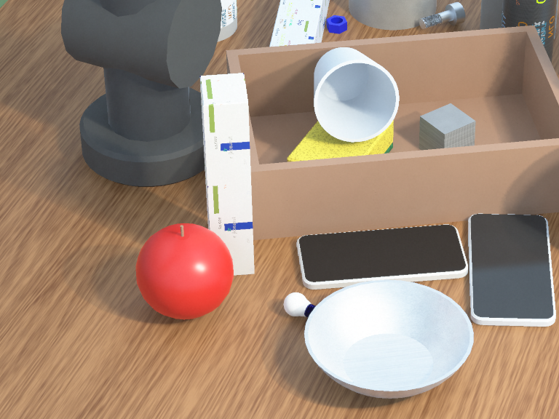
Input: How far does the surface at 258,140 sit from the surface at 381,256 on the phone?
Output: 22 centimeters
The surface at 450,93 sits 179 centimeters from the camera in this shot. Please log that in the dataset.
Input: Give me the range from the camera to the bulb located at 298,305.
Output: 153 centimeters
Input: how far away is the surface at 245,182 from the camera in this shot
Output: 153 centimeters
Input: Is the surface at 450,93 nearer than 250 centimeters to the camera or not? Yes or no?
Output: Yes
